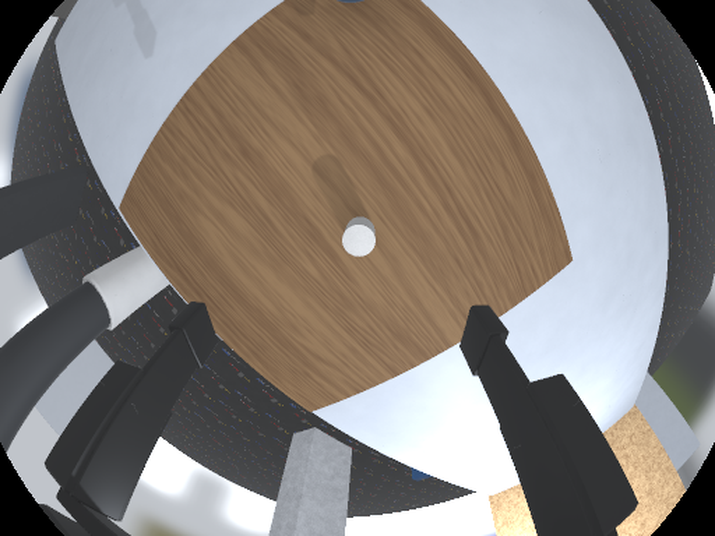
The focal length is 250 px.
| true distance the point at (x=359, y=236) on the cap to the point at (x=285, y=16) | 186 mm |
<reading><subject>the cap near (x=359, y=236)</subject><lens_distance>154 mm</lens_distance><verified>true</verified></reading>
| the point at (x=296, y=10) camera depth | 110 mm |
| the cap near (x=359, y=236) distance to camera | 154 mm |
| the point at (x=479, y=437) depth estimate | 294 mm |
